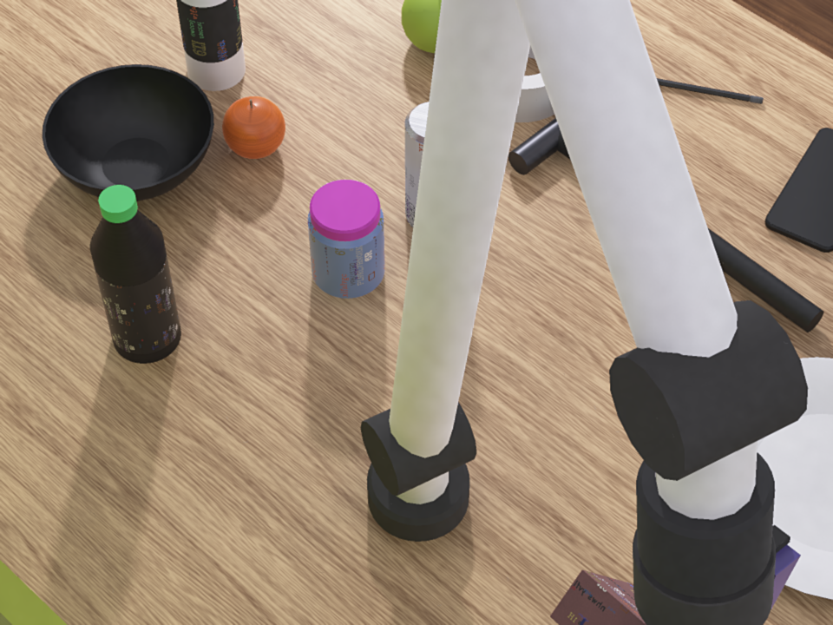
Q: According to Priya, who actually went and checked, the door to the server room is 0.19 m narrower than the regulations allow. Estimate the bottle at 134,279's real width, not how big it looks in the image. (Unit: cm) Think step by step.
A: Distance: about 143.9 cm
Edges: (98, 282), (168, 265)
Size in the image = sqrt((168 - 98)^2 + (282 - 265)^2) = 72 px
Focal length: about 1690 px
Real size = distance * size in the image / focal length = 143.9 * 72 / 1690 = 6.1 cm
